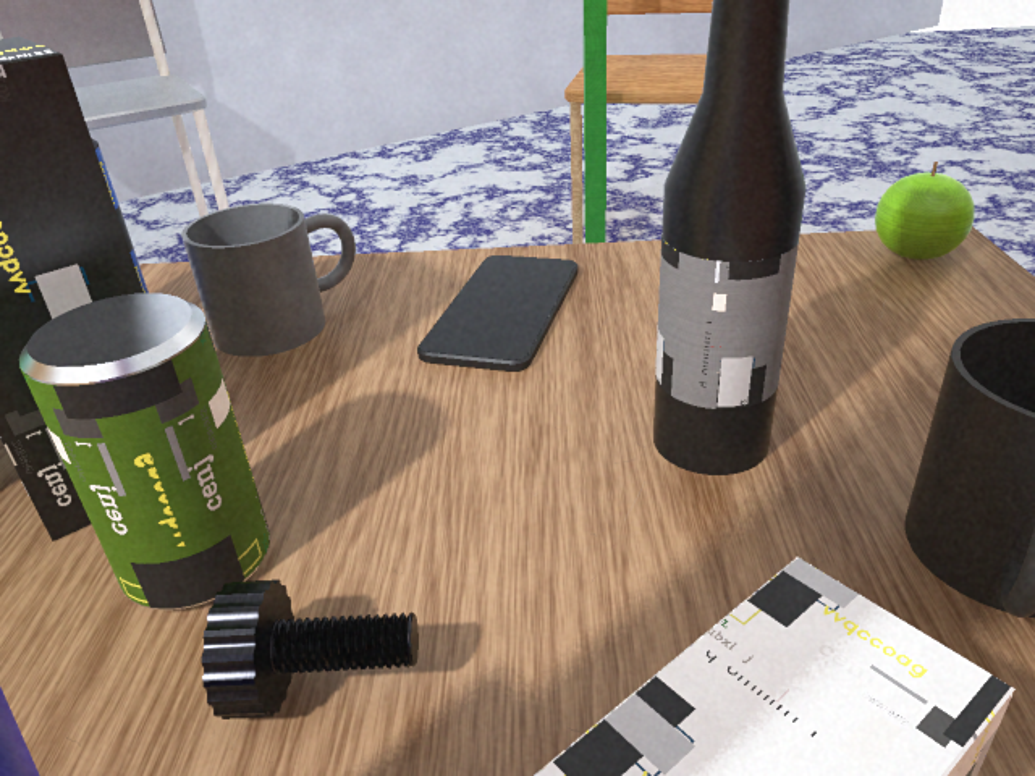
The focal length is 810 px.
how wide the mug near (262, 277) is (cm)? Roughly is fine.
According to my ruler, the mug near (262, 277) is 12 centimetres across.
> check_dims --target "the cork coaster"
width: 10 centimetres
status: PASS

12

